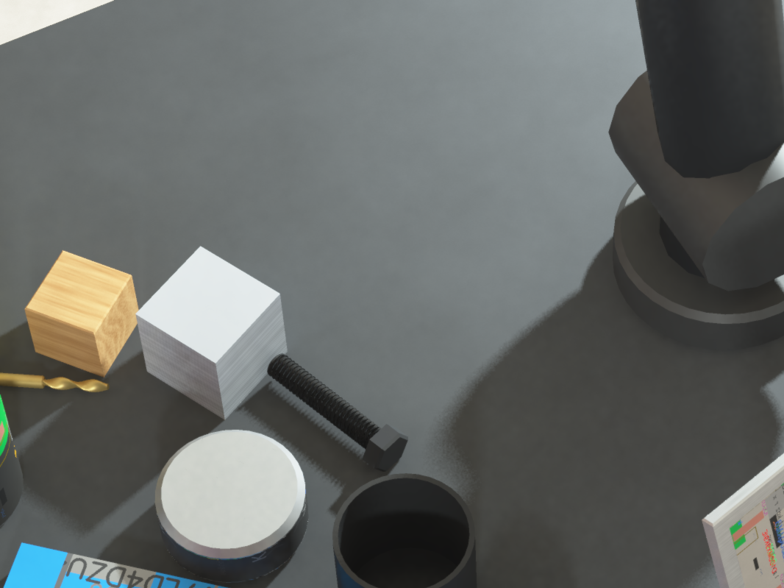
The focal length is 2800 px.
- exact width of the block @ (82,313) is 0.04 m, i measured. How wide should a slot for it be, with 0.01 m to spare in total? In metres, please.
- 0.05 m
